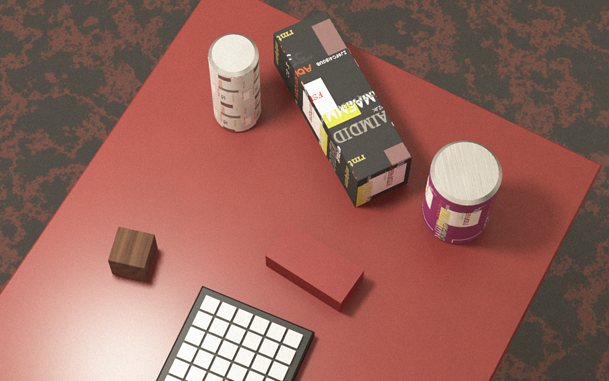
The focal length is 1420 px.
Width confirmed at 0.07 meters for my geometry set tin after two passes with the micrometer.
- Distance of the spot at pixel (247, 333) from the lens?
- 1.49 meters.
